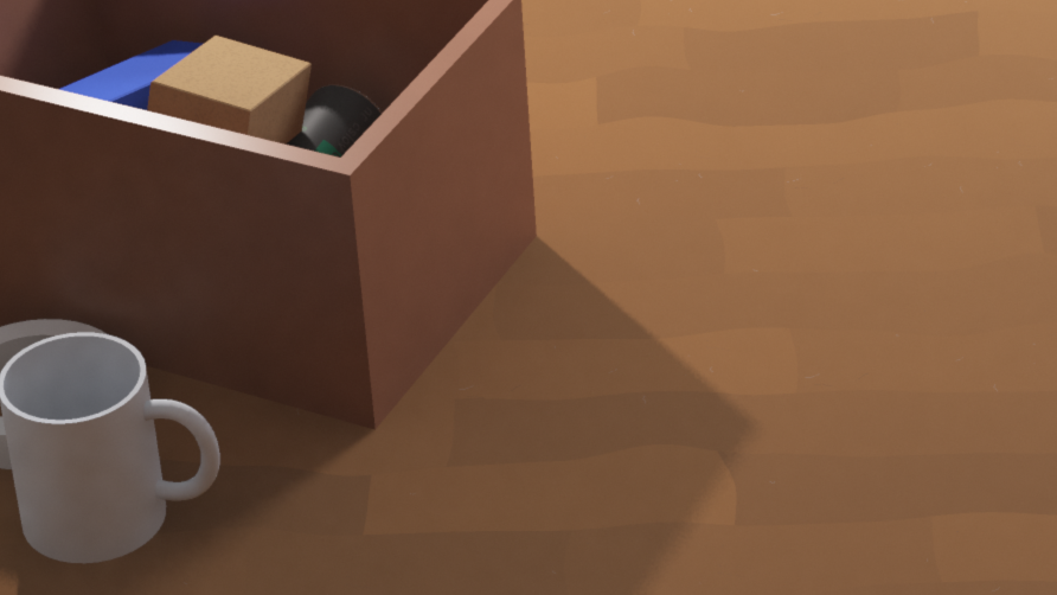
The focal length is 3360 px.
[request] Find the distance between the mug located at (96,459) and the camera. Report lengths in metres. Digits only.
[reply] 1.74
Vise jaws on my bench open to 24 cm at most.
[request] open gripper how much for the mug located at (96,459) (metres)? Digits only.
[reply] 0.1
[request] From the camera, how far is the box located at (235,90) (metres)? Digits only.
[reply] 1.86
